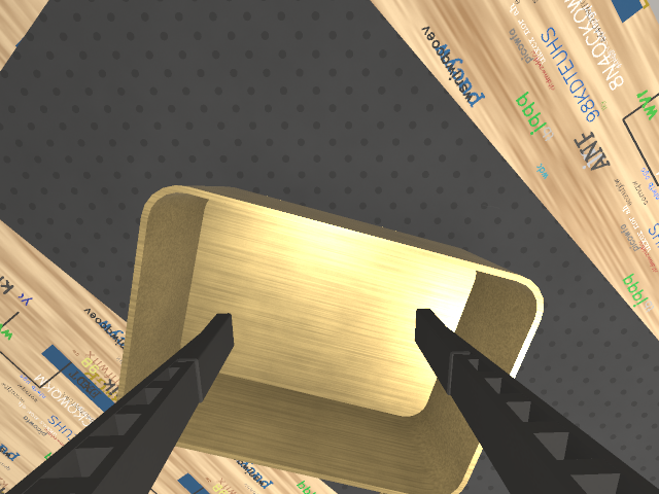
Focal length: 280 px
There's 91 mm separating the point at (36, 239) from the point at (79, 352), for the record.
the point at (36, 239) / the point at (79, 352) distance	91 mm
